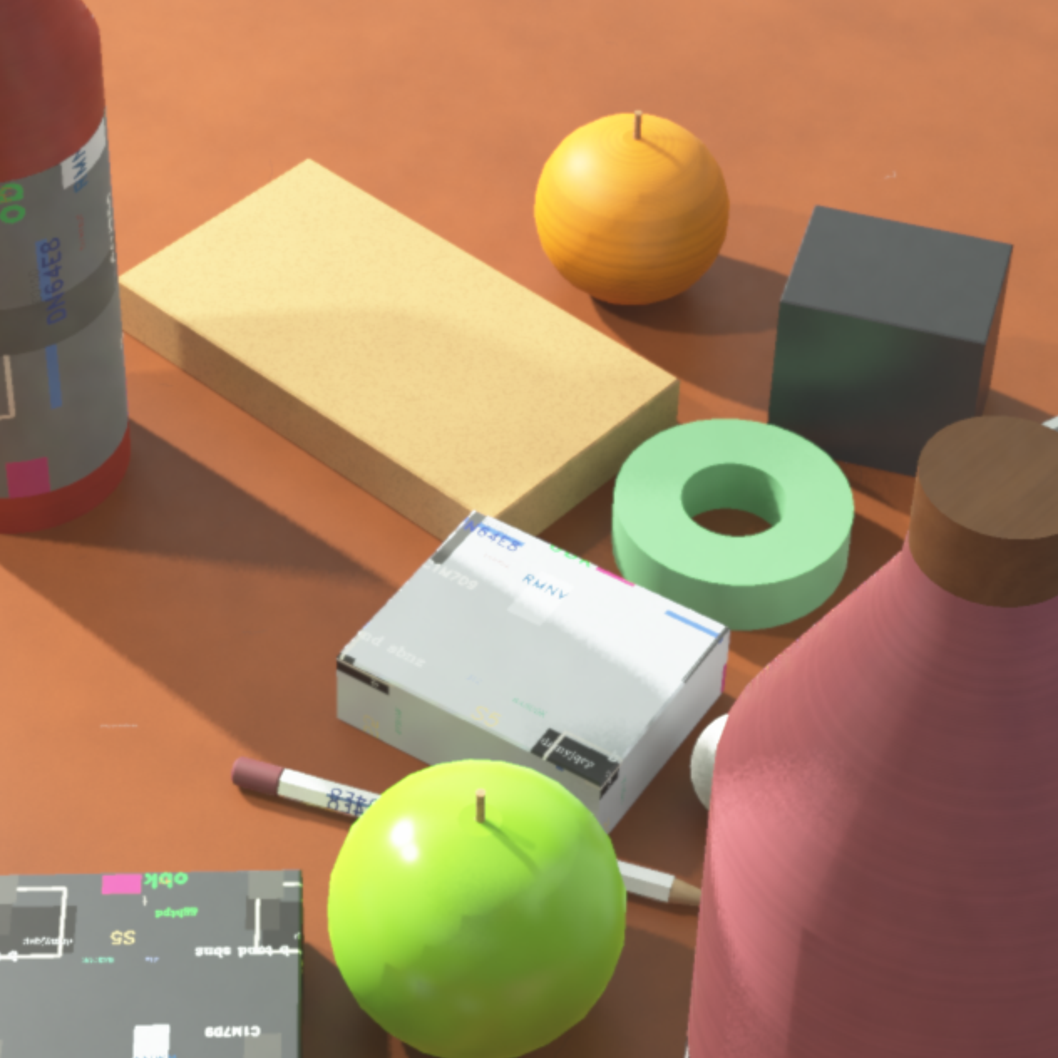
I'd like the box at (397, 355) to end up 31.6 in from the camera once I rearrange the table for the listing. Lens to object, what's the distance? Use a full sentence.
Along the camera's viewing axis, the box at (397, 355) is 38.7 in out.
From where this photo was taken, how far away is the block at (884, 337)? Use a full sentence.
The distance between the lens and the block at (884, 337) is 37.2 in.
